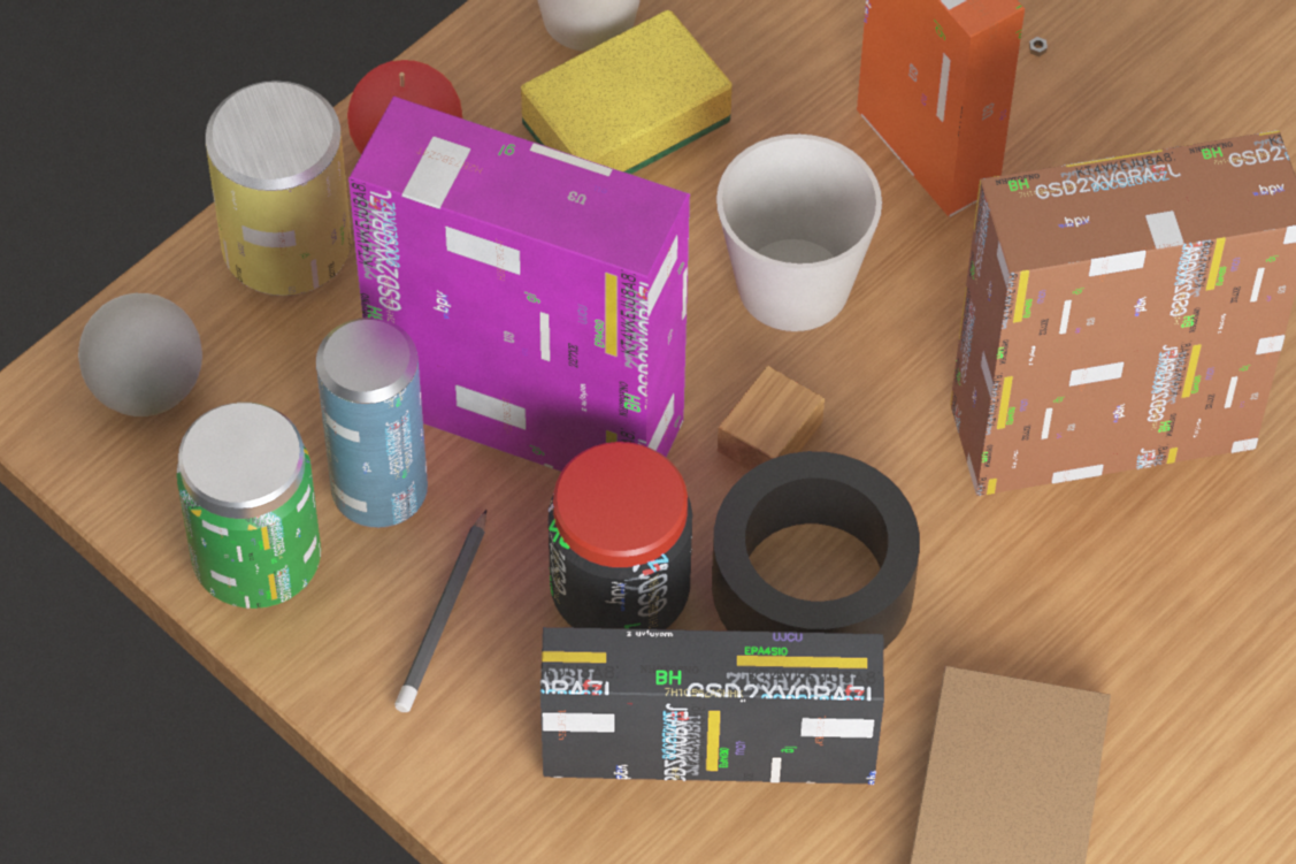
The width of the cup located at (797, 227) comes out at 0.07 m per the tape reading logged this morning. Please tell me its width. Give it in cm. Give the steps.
Real span = 7.0 cm (given)
No estimate is needed, so the answer is 7.0 cm.
